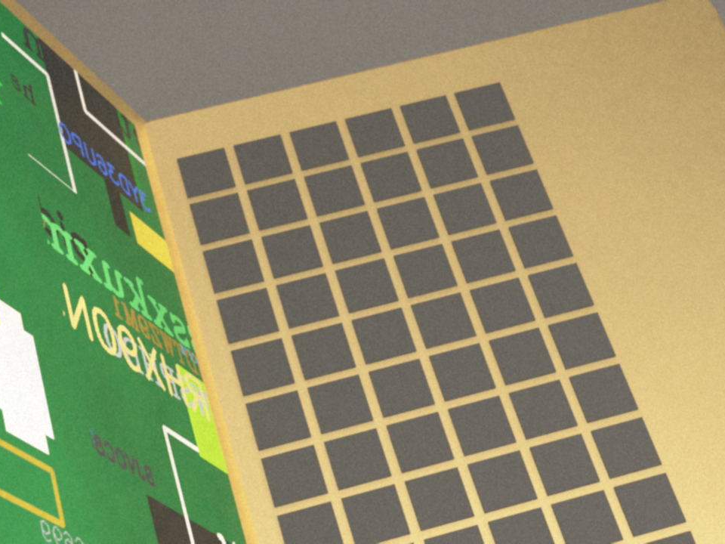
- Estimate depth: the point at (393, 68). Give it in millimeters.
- 579 millimeters
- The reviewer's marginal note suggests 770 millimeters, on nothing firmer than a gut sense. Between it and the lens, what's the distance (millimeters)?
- 579 millimeters
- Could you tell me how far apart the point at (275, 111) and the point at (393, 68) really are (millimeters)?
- 43 millimeters
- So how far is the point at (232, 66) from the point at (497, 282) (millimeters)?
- 133 millimeters
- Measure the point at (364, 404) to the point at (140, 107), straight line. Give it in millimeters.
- 147 millimeters
